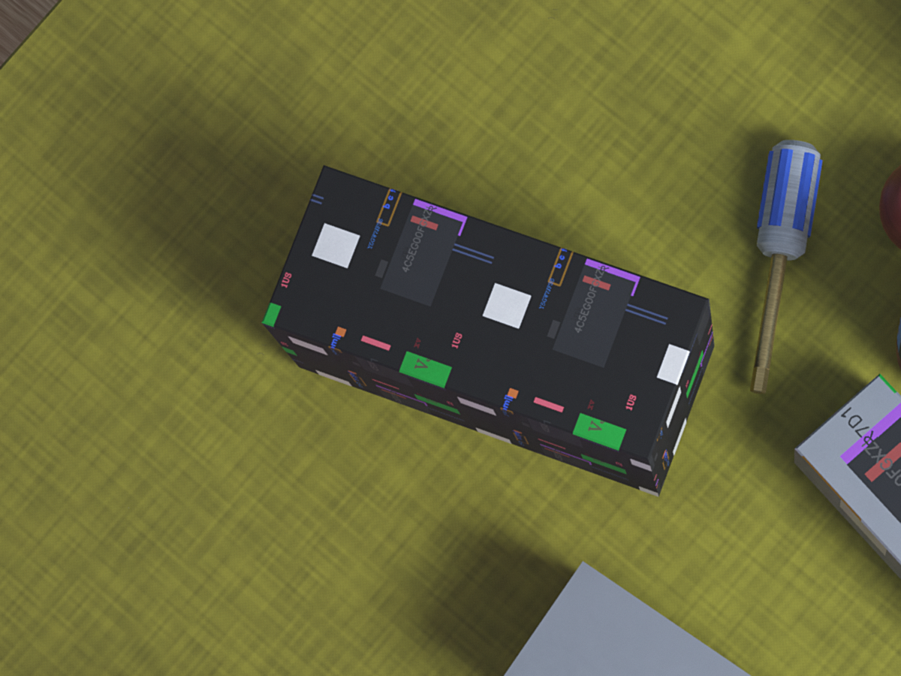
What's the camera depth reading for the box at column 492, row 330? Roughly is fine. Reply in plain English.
It's 45 in away.
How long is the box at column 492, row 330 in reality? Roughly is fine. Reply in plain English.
It's about 7 in long.
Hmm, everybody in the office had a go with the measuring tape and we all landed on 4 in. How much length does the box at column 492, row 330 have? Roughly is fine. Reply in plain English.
4 in end to end.
